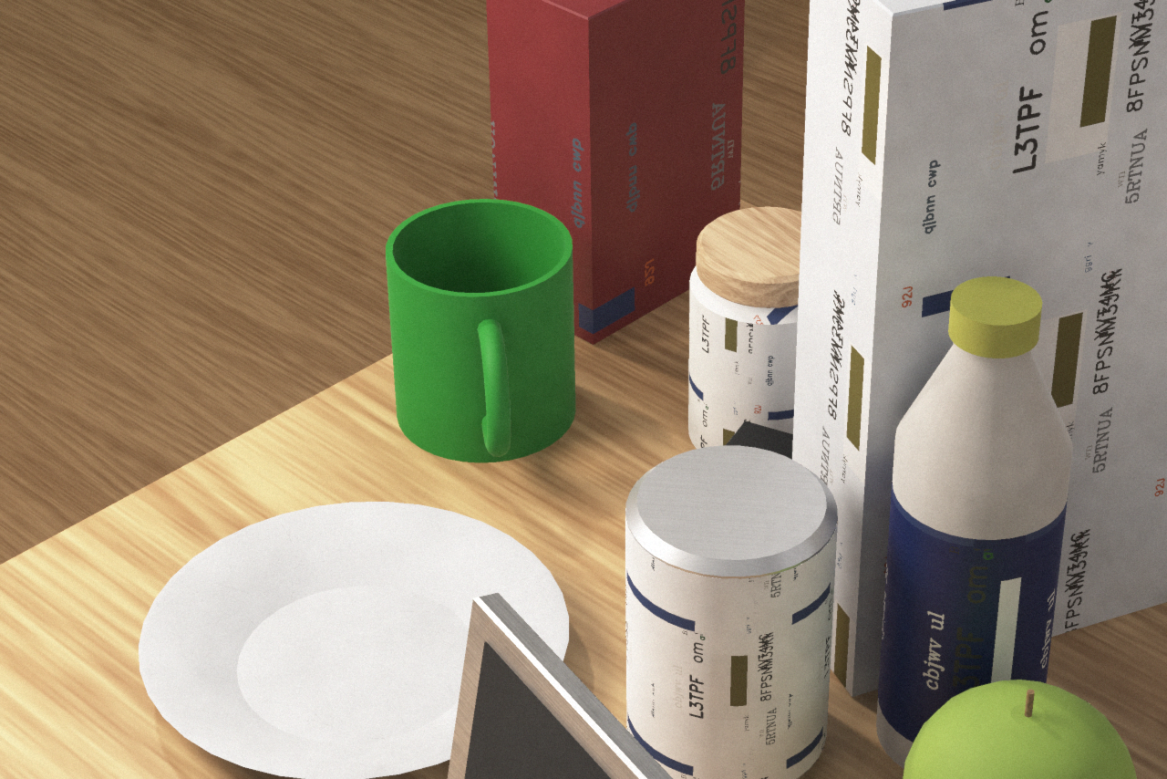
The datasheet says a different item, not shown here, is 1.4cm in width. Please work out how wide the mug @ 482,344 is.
7.7cm.
